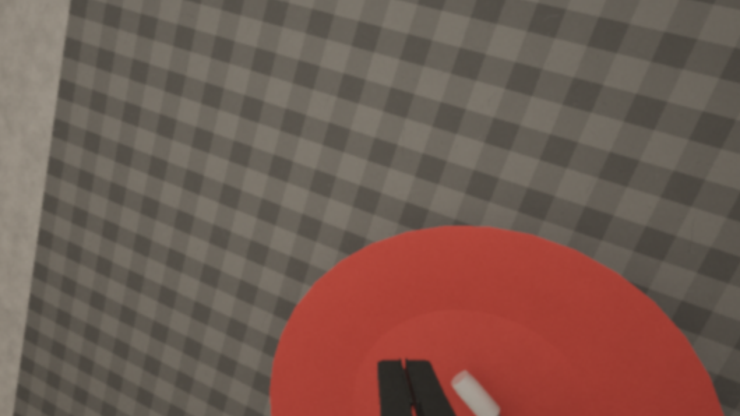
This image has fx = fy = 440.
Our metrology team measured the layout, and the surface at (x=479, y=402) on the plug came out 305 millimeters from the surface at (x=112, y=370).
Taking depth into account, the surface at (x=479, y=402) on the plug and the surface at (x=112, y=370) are 305 millimeters apart.
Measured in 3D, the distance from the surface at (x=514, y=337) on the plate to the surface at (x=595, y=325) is 45 millimeters.
